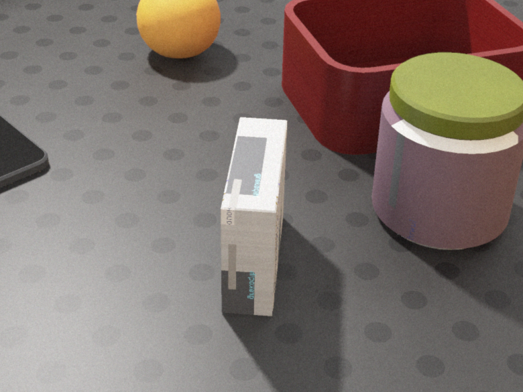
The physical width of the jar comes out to 8.3 cm.
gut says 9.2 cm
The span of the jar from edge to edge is 8.3 cm.
